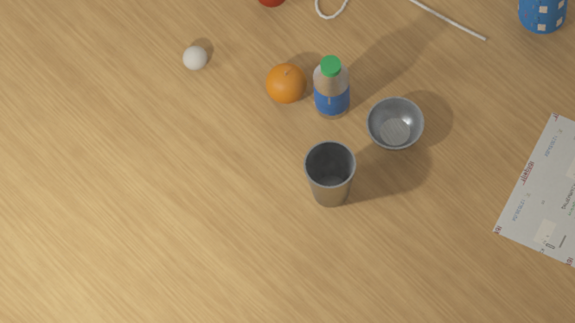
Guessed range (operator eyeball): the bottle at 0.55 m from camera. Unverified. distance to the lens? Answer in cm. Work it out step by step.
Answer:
True span ≈ 5.0 cm
Opposite edges: (314, 88), (349, 86)
Span in pixels = √((349 − 314)² + (88 − 86)²) = 35 px
Focal length ≈ 2980 px
Depth = focal length × true span ÷ span in pixels = 2980 × 5.0 ÷ 35 = 425.7 cm
